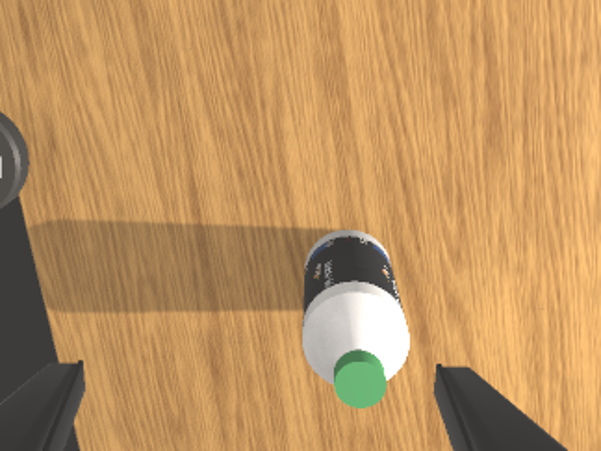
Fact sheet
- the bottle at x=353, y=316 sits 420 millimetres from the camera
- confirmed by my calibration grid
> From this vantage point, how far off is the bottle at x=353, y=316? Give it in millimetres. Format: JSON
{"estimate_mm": 420}
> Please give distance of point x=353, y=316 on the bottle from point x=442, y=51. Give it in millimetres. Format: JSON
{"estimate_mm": 194}
